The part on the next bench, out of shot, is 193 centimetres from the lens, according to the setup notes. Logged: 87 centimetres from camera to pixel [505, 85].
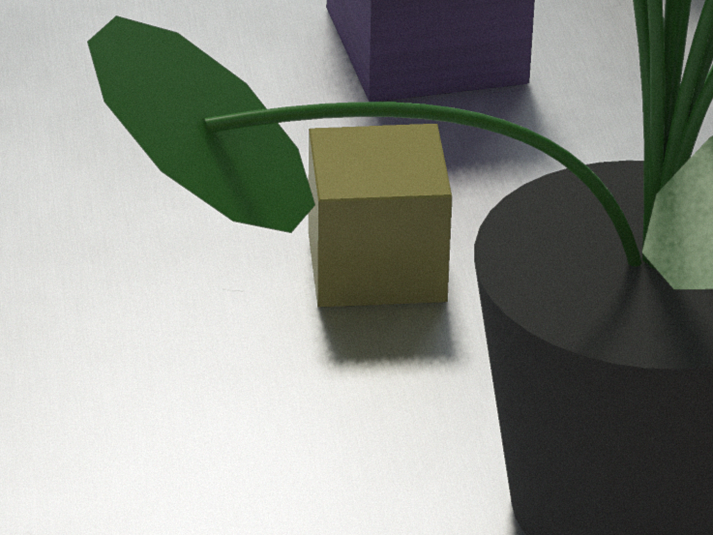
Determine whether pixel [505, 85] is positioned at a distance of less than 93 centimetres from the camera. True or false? true
